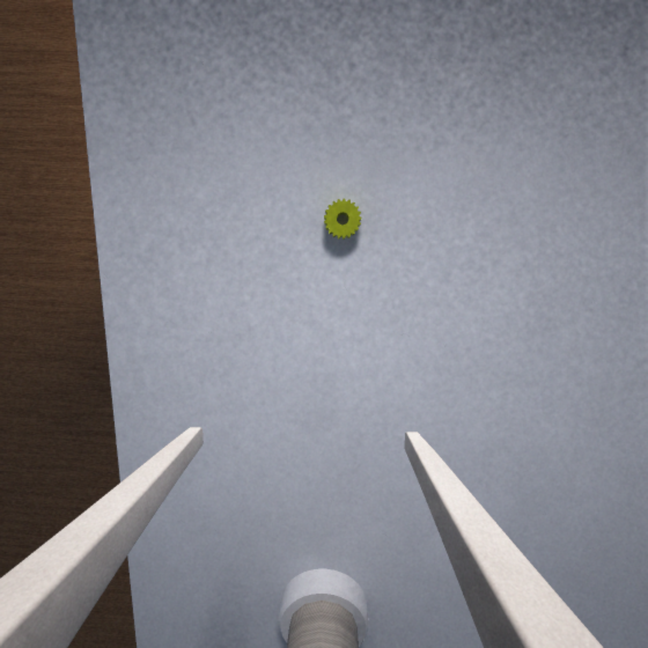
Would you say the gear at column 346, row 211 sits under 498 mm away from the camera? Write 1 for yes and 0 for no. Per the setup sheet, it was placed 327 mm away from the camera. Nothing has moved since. 1
